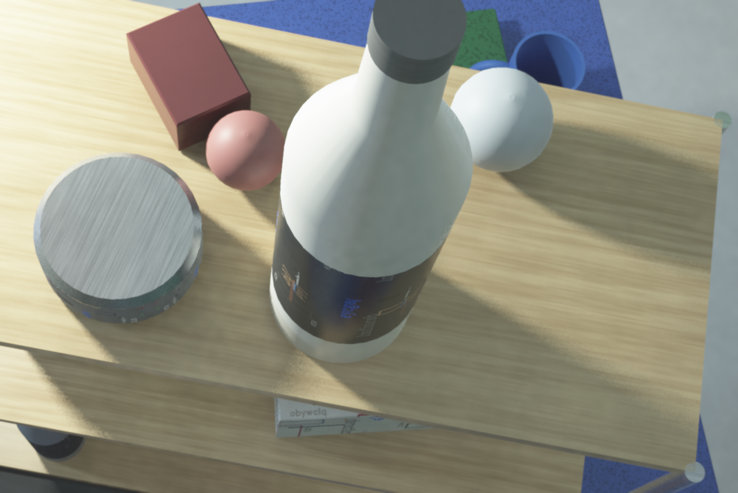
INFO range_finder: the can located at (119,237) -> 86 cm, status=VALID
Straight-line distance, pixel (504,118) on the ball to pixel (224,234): 21.6 cm.
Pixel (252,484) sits 149.9 cm from the camera.
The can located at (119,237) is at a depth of 86 cm.
